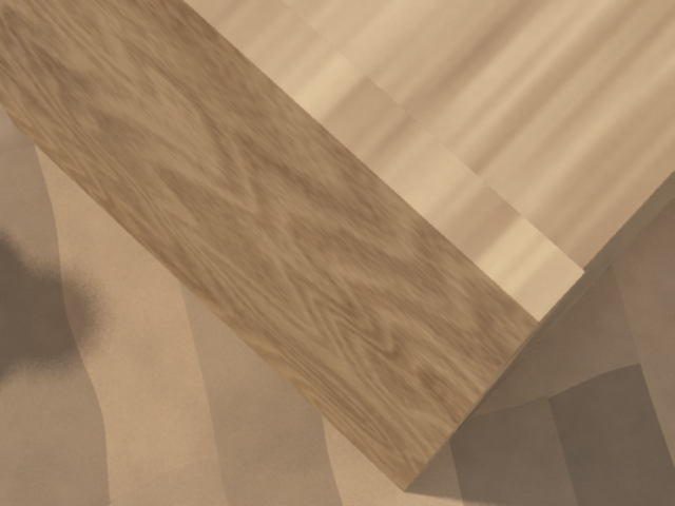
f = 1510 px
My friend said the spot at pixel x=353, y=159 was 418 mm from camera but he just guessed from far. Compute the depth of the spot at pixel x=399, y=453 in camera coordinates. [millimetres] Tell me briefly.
It's roughly 415 mm from the lens.
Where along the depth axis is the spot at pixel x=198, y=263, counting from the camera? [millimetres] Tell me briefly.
Roughly 421 mm.
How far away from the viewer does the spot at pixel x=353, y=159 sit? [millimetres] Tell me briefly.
About 197 mm from the camera.
